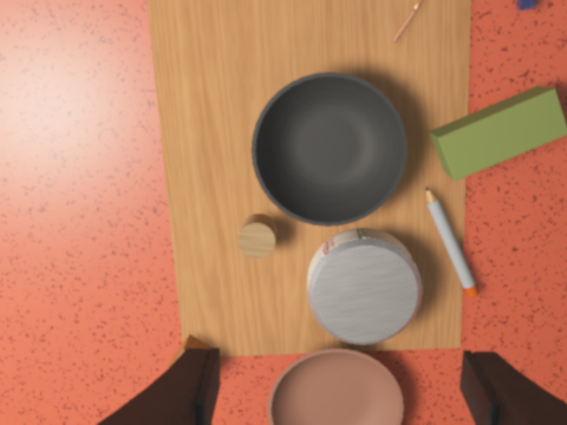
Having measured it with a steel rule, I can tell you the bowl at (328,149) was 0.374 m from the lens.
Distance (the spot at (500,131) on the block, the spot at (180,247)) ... 0.214 m.
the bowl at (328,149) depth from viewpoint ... 0.374 m.
